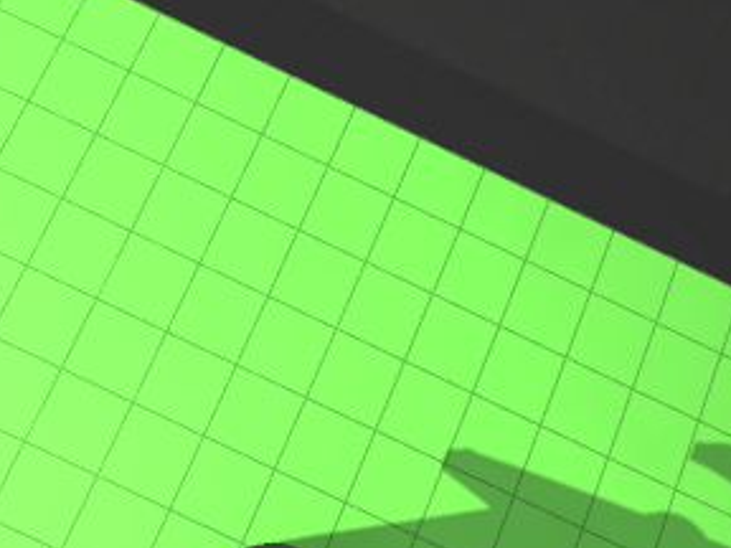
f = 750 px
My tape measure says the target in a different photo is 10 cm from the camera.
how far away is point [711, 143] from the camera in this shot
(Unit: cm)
129.8 cm
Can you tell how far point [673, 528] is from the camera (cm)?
26.9 cm
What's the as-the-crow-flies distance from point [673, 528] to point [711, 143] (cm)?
114.8 cm
